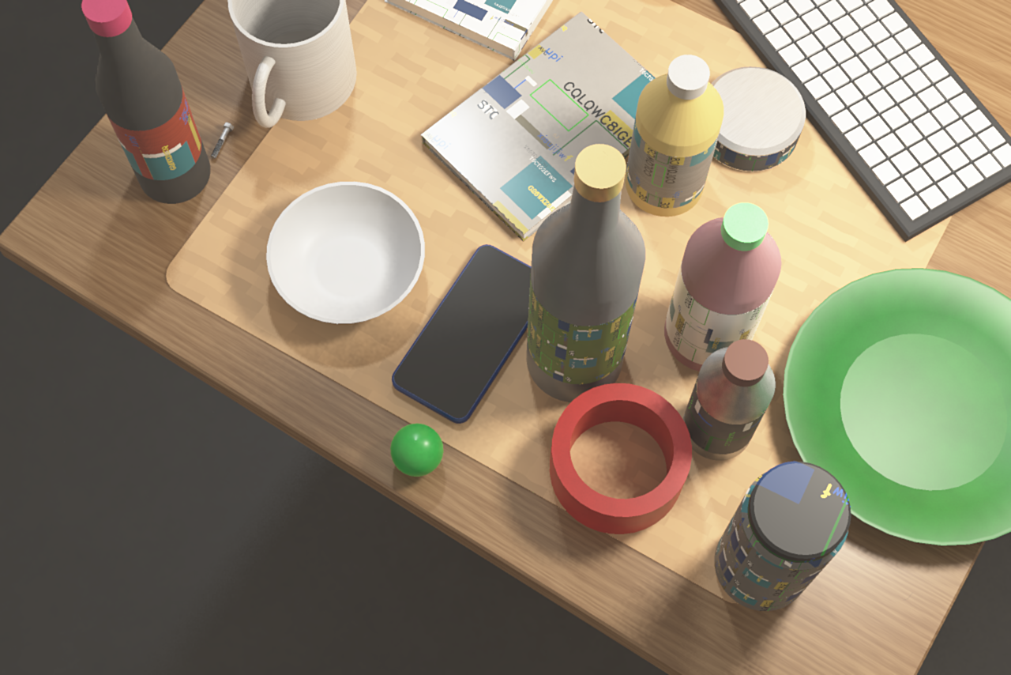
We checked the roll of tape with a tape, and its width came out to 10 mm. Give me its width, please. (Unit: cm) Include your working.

10 mm can't be right, so I'll go by the picture.
Distance ≈ 103.6 cm
Edges: (554, 432), (683, 484)
Apparent span = √((683 − 554)² + (484 − 432)²) = 139 px
Focal length ≈ 1420 px
True span = distance × apparent span / focal length = 103.6 × 139 / 1420 = 10.1 cm
